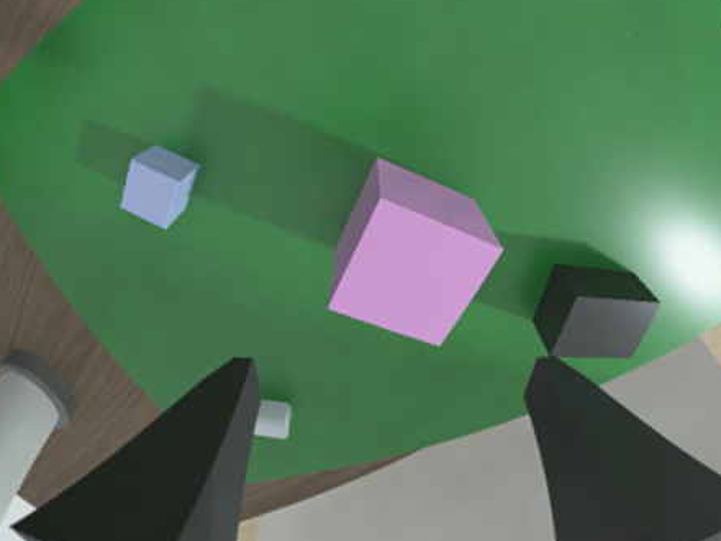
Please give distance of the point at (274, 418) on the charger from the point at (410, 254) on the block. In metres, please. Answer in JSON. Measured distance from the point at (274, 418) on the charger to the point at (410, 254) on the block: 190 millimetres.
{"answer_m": 0.19}
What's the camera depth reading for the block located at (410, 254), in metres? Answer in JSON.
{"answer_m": 0.184}
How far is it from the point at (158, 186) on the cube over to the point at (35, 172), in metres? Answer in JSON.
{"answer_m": 0.123}
